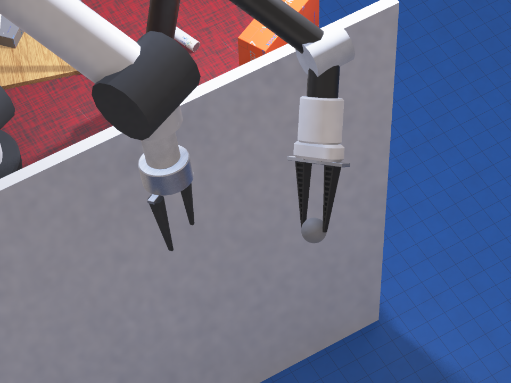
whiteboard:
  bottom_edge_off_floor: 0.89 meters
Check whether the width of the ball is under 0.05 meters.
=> Yes.
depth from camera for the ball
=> 2.61 meters.
